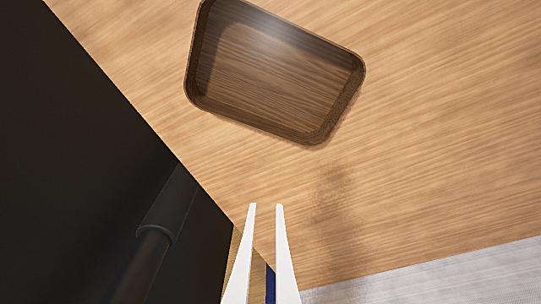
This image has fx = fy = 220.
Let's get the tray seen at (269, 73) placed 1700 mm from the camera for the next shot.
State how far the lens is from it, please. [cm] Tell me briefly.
Depth: 32.4 centimeters.
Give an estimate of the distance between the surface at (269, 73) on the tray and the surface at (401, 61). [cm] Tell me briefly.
About 19.3 centimeters.
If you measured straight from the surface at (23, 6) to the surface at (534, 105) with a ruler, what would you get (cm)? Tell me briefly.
Estimated: 108.7 centimeters.
